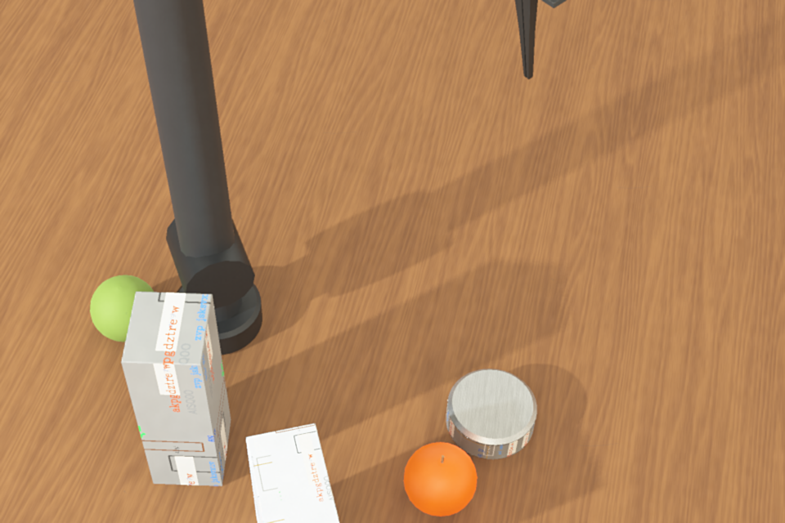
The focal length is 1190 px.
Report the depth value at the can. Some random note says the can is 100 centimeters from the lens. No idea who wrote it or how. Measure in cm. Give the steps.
Actual size ≈ 8.3 cm
Edges: (447, 405), (534, 422)
Size in pixels = √((534 − 447)² + (422 − 405)²) = 89 px
Distance from the camera = focal length × actual size ÷ size in pixels = 1190 × 8.3 ÷ 89 = 111.0 cm
